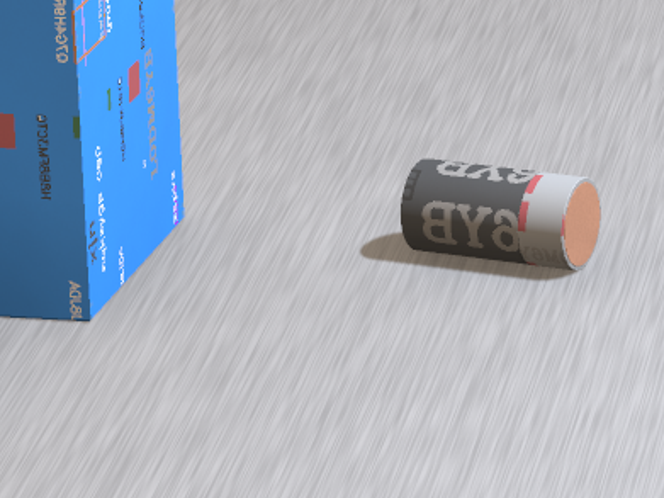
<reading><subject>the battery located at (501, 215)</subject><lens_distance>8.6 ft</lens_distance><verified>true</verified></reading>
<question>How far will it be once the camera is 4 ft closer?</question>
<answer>4.6 ft</answer>
